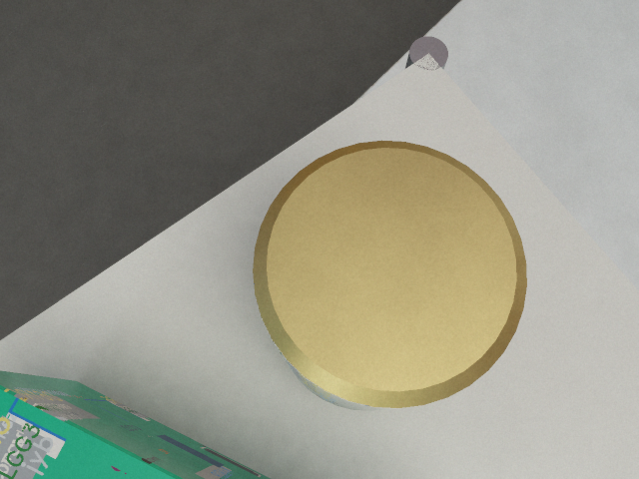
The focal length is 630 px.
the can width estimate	2.9 inches.
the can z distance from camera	6.5 inches.
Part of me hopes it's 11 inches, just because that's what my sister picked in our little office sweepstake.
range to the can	6.5 inches.
